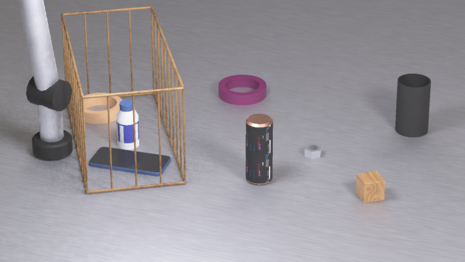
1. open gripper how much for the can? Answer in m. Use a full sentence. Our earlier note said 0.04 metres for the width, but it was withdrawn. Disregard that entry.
The width of the can is 0.05 metres.
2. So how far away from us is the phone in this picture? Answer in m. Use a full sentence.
In camera coordinates, the phone has a depth of 2.94 metres.
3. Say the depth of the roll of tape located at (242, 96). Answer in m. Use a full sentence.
Relative to the camera, the roll of tape located at (242, 96) sits at a depth of 3.17 metres.
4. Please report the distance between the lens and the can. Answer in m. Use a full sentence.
The depth of the can is 2.83 metres.
